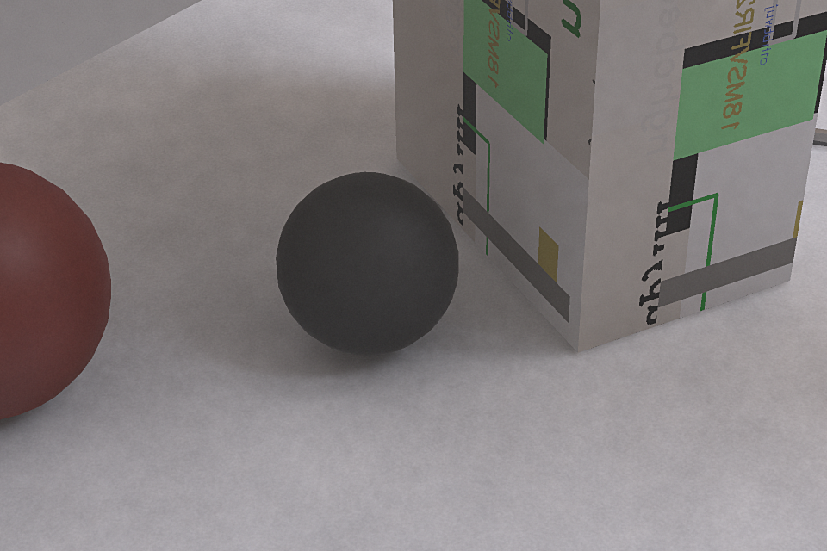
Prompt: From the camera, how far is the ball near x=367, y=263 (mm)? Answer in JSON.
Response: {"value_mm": 327}

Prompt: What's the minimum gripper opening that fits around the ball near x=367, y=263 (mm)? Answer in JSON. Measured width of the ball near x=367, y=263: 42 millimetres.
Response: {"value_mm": 42}

